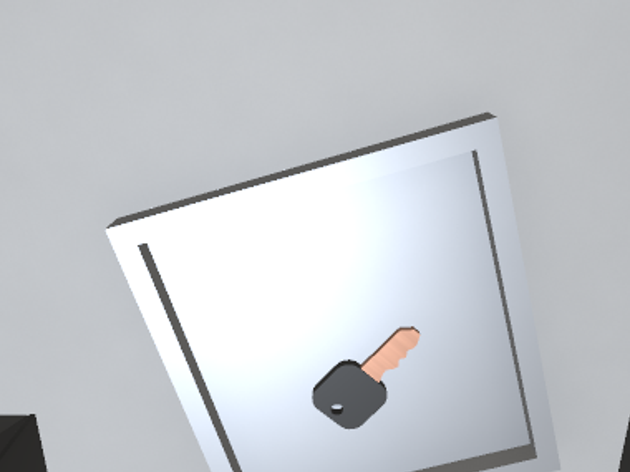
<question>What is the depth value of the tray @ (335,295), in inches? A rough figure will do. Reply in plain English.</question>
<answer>Relative to the camera, the tray @ (335,295) sits at a depth of 8 in.</answer>
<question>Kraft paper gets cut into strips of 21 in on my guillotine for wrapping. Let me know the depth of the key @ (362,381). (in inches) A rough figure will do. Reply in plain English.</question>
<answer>The range from the camera to the key @ (362,381) is 8 in.</answer>
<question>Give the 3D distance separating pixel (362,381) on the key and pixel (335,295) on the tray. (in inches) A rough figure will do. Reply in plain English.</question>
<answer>The direct distance between pixel (362,381) on the key and pixel (335,295) on the tray works out to 1 in.</answer>
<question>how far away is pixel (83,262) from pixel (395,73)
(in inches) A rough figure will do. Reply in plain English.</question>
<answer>A straight line from pixel (395,73) to pixel (83,262) would be 4 in long.</answer>
